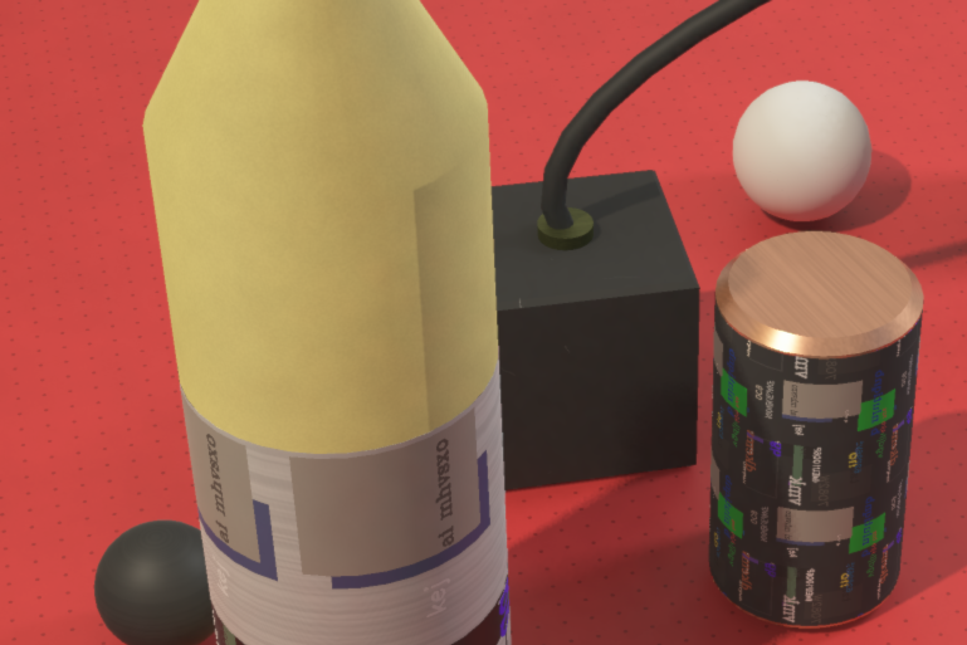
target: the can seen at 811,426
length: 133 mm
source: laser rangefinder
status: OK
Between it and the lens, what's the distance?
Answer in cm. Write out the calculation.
Actual size ≈ 13.3 cm (your figure)
Edges: (810, 628), (820, 232)
Size in pixels = √((820 − 810)² + (628 − 232)²) = 396 px
Focal length ≈ 2520 px
Depth = focal length × actual size / size in pixels = 2520 × 13.3 / 396 = 84.6 cm
